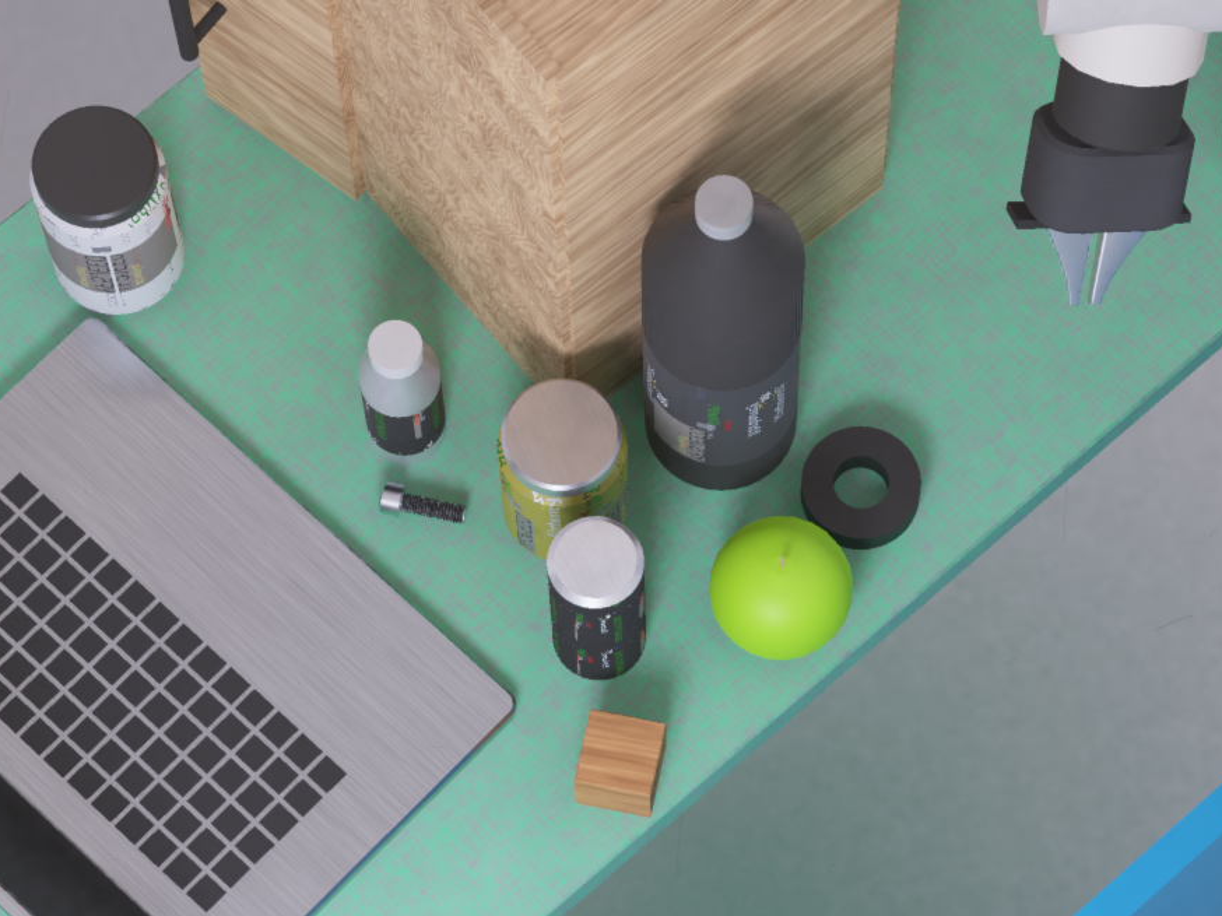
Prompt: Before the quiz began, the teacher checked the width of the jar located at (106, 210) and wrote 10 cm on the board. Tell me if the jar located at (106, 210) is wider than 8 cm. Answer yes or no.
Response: yes

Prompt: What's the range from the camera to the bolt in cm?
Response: 388

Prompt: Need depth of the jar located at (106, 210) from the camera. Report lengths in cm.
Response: 378

